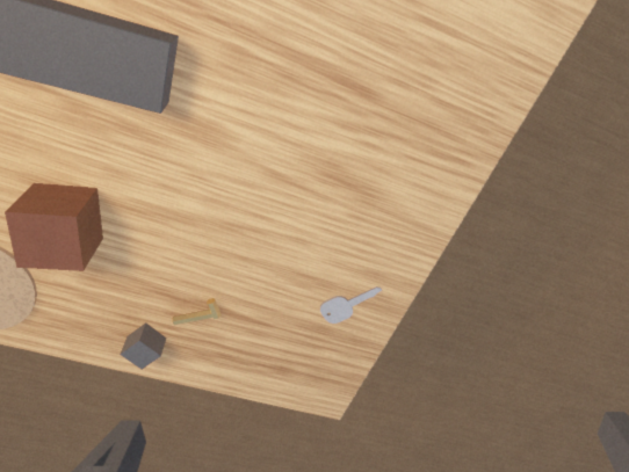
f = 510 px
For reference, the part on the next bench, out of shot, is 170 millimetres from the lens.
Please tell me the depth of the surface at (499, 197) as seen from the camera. Its depth is about 1394 millimetres.
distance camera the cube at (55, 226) It's 368 millimetres away.
